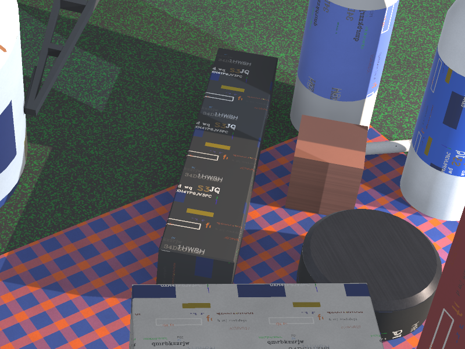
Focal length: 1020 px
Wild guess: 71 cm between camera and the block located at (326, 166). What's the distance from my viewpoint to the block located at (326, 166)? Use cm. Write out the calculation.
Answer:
Actual span: about 4.5 cm
Endpoints: (293, 161), (362, 173)
Apparent span = sqrt((362 - 293)^2 + (173 - 161)^2) = 70 px
Distance from the camera = focal length * actual span / apparent span = 1020 * 4.5 / 70 = 65.6 cm
